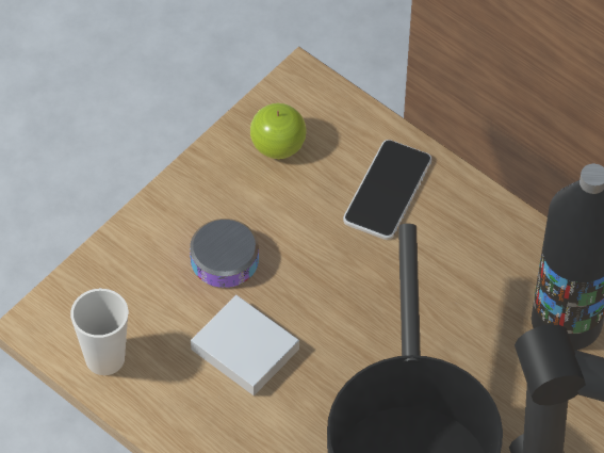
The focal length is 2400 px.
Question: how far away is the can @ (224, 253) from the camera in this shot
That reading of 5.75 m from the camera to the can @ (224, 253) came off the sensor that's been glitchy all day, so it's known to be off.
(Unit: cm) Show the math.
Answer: True size: about 8.4 cm
Opposite edges: (190, 253), (258, 253)
Size in the image = 258 - 190 = 68 px
Distance = focal length * true size / size in the image = 2400 * 8.4 / 68 = 296.5 cm
